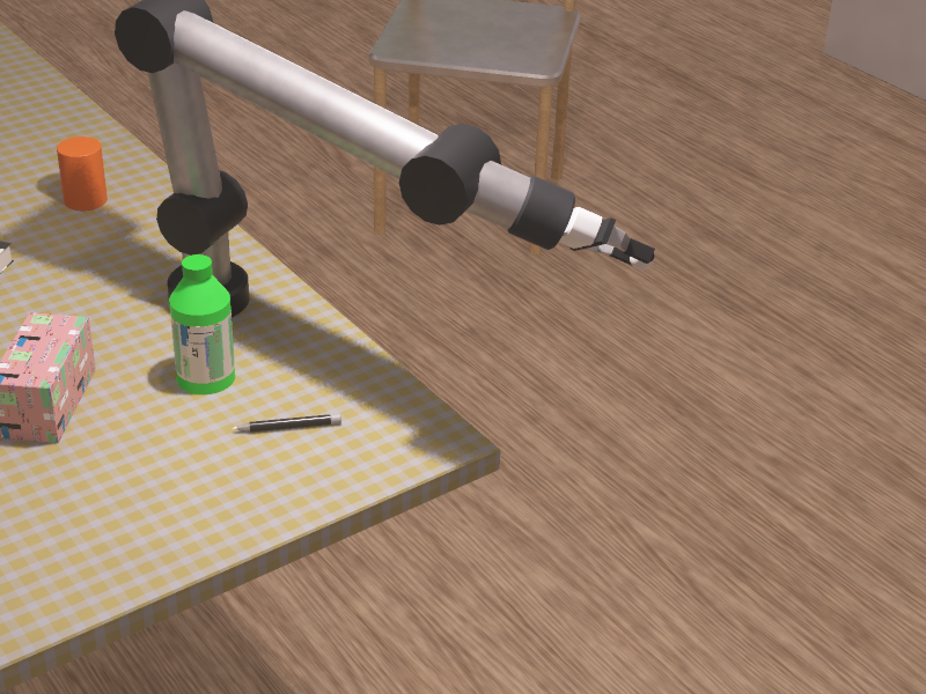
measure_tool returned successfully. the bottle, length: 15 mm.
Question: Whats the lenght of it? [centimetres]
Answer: That 15 mm doesn't fit this picture. I'd estimate 15 centimetres.

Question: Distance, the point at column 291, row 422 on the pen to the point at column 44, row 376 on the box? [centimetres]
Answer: Somewhere around 25 centimetres.

